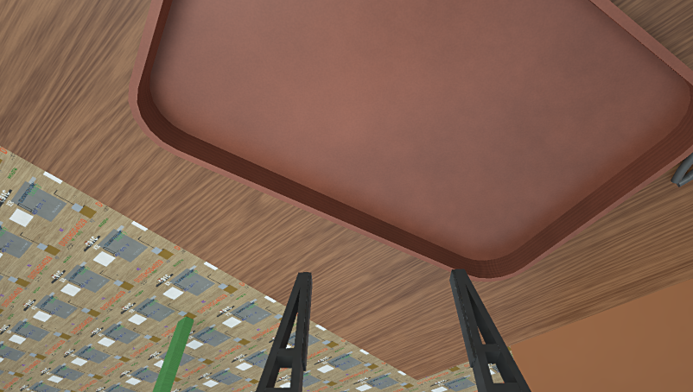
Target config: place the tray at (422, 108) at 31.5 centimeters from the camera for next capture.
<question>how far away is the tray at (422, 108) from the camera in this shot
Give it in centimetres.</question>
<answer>19.4</answer>
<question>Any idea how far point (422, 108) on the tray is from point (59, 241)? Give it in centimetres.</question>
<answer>180.2</answer>
